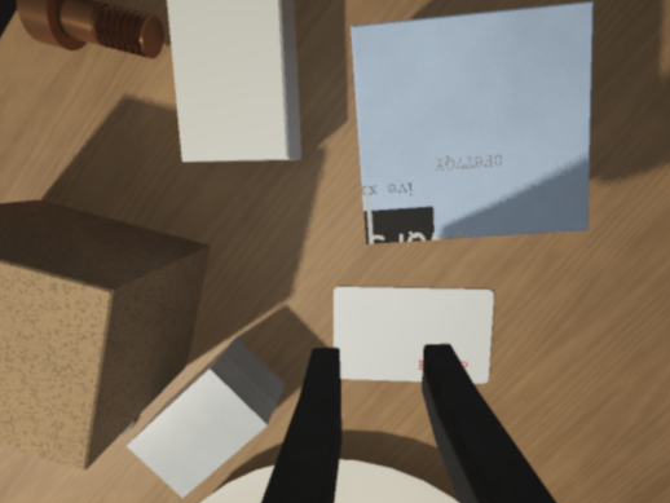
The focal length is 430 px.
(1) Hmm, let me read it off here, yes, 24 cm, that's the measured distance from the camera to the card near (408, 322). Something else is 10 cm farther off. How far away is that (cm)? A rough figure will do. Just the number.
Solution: 34
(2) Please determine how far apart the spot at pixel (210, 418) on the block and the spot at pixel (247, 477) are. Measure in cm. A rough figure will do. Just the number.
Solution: 6
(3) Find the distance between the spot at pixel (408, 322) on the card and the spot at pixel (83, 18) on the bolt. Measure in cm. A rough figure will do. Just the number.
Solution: 22
